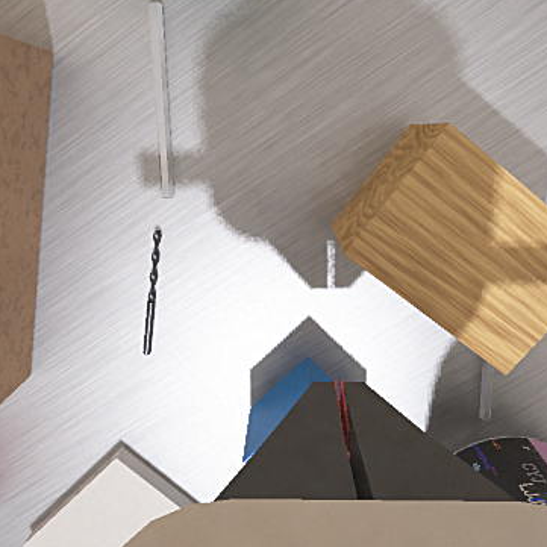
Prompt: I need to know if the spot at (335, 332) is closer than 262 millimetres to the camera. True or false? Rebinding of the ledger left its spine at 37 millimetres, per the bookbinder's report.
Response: True.

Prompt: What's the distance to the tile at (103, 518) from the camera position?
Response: 205 millimetres.

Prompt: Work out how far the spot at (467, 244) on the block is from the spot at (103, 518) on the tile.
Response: 180 millimetres.

